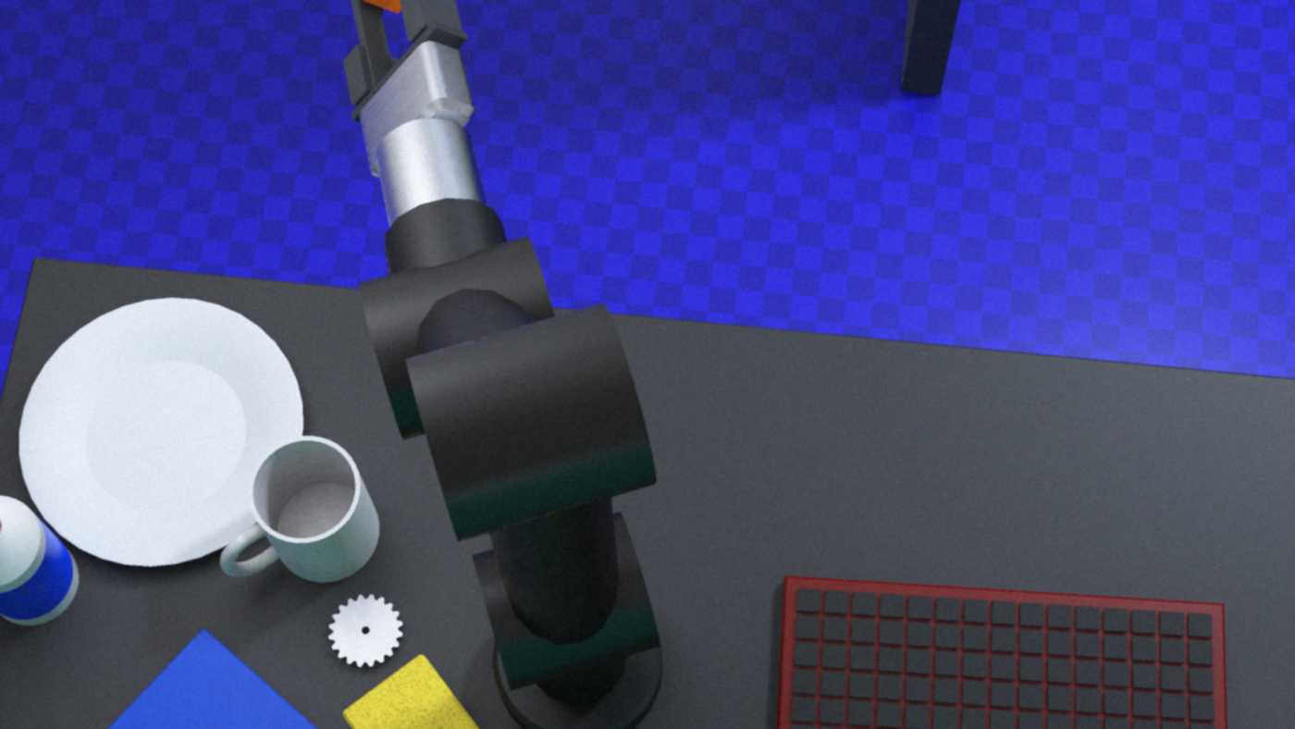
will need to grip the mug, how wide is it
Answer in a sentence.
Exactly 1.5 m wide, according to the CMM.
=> About 0.08 m, going by the photo. Is 1.5 m a typo?
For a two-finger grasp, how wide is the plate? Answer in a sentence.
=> I'd say 0.17 m.
